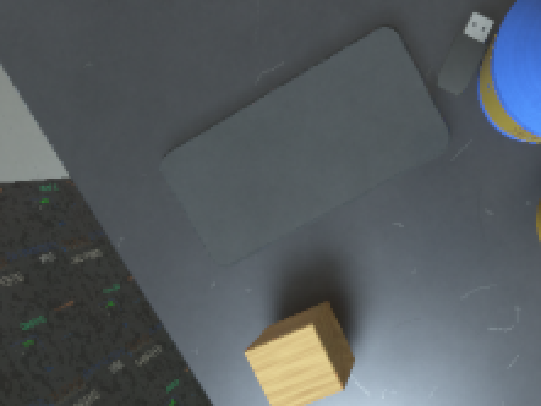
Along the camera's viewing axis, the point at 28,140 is 113 cm out.
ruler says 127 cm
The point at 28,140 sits 127 cm from the camera.
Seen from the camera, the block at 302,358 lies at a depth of 34 cm.
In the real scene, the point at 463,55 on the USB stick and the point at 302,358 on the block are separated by 20 cm, point to point.
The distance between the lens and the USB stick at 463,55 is 34 cm.
